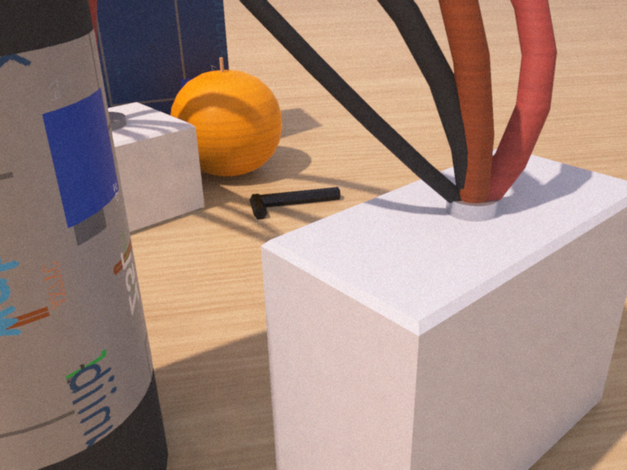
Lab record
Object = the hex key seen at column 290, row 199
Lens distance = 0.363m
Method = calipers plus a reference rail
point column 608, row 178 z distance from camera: 0.182m
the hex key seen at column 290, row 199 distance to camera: 0.363m
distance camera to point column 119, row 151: 0.316m
